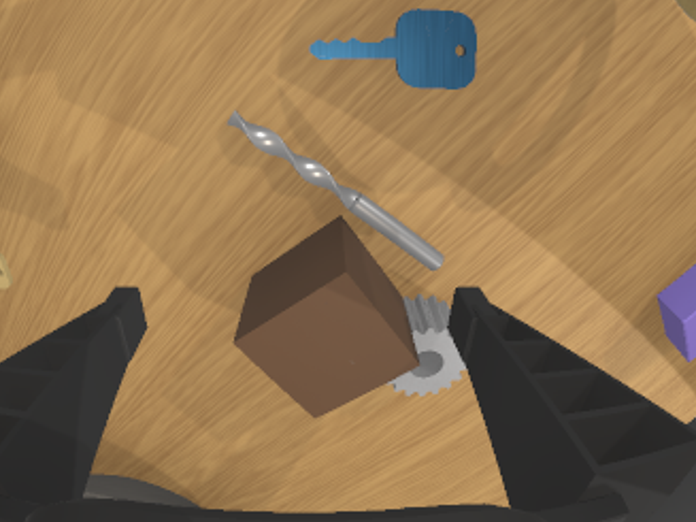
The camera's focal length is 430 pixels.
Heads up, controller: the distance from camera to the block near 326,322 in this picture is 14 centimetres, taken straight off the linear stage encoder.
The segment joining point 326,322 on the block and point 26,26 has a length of 17 centimetres.
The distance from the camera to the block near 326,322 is 14 centimetres.
